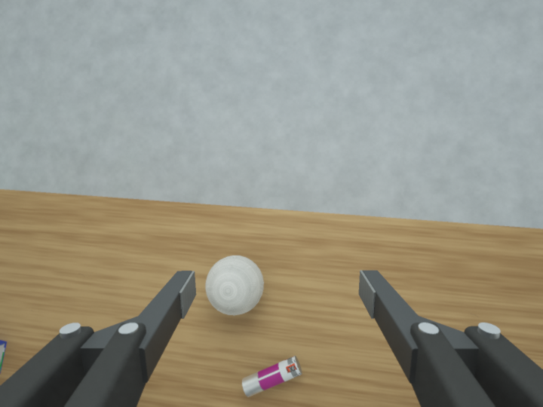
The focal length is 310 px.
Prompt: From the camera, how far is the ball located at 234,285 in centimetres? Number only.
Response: 32.2

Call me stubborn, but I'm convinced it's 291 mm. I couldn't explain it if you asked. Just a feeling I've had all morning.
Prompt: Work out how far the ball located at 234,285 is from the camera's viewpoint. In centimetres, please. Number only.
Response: 32.2

